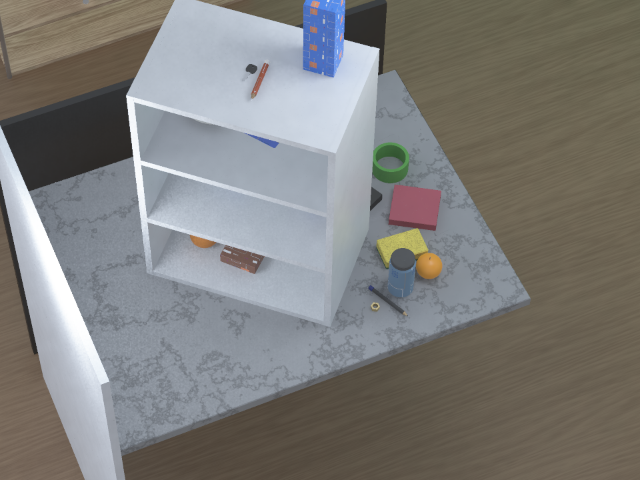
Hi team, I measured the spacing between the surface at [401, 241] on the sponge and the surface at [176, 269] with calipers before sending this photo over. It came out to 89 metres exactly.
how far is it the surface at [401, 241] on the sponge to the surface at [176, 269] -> Roughly 0.55 metres. The 89 metres figure must have the wrong number or unit.
